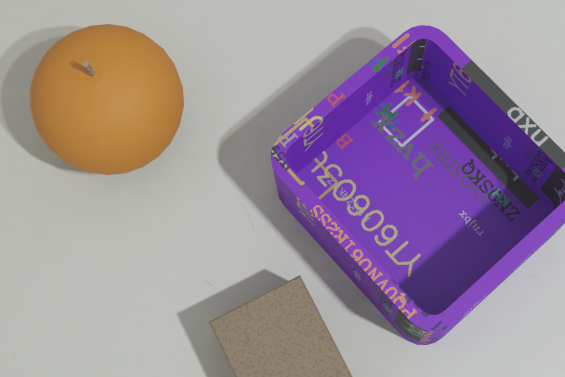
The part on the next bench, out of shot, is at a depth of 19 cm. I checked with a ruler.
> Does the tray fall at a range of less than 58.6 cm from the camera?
yes
